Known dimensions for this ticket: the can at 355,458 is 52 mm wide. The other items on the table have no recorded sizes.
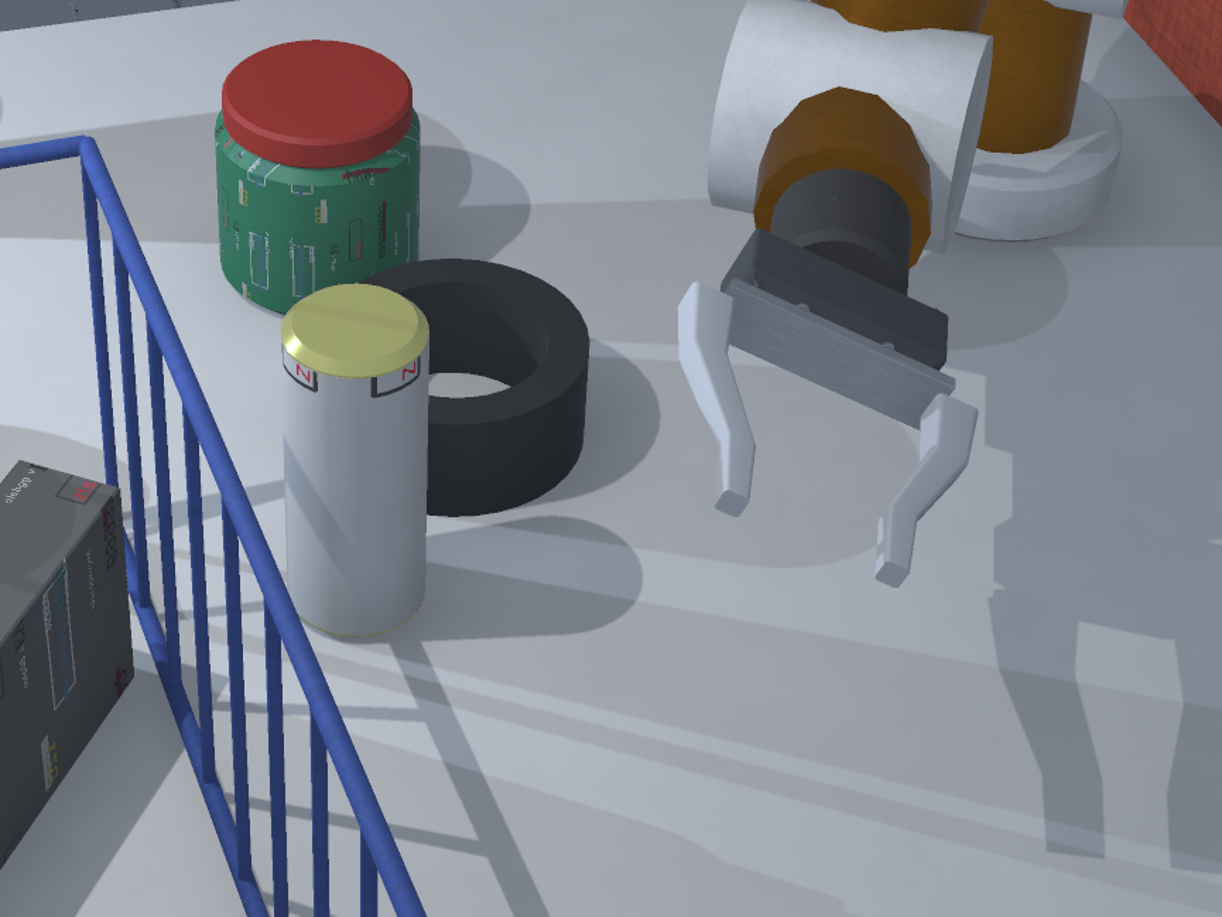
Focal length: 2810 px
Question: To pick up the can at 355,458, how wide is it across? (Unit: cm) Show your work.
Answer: Real size = 5.2 cm (as stated)
Answer: 5.2 cm
